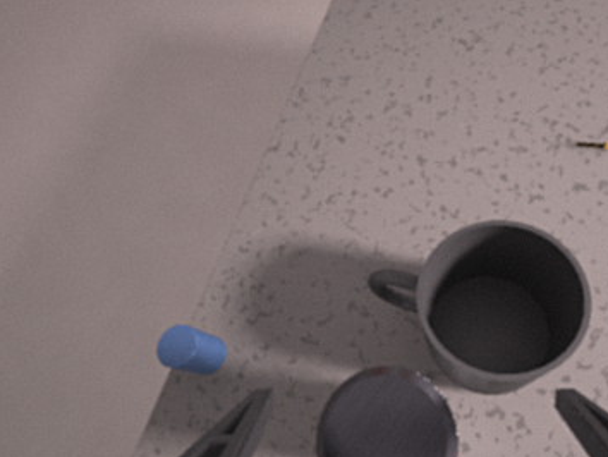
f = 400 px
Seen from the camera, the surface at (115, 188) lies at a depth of 146 centimetres.
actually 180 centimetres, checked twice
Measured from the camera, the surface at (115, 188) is 180 centimetres away.
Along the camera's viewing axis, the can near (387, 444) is 16 centimetres out.
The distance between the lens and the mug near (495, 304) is 32 centimetres.
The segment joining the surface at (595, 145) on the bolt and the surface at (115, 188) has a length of 175 centimetres.
